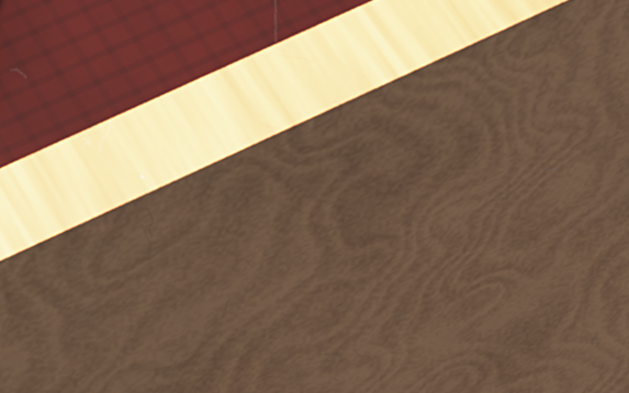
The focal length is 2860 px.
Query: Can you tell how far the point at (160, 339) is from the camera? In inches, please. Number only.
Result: 25.3
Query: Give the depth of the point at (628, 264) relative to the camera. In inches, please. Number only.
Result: 29
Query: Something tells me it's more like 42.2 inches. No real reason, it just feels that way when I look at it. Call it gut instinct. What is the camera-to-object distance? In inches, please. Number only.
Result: 29
